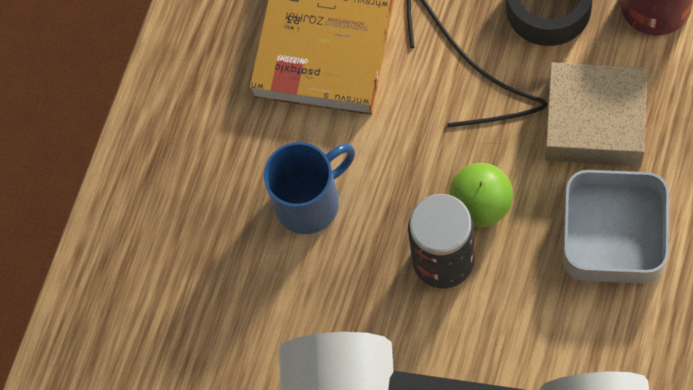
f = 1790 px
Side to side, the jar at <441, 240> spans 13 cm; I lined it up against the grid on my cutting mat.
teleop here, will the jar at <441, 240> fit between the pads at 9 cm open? no
